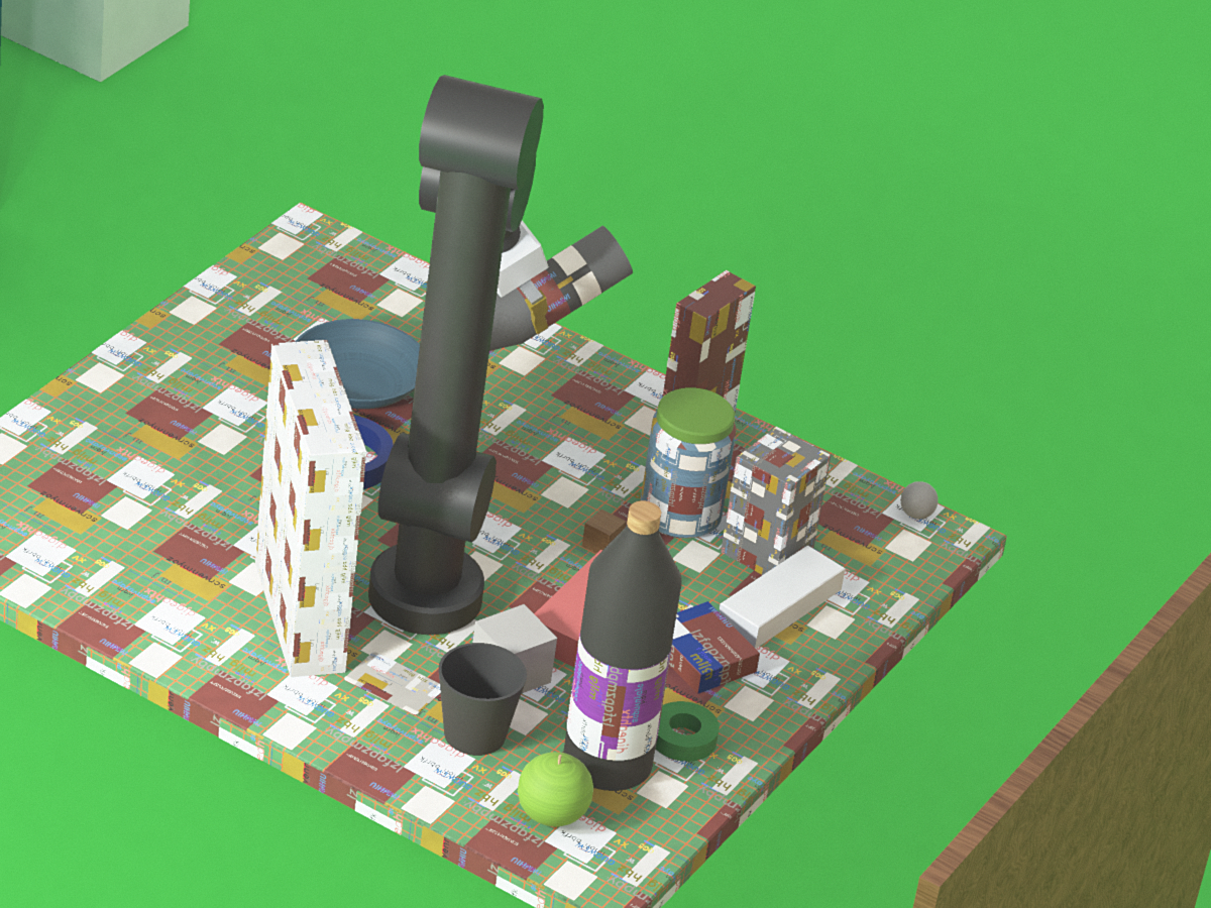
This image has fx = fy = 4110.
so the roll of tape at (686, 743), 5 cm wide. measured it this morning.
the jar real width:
7 cm
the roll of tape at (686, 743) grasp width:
5 cm
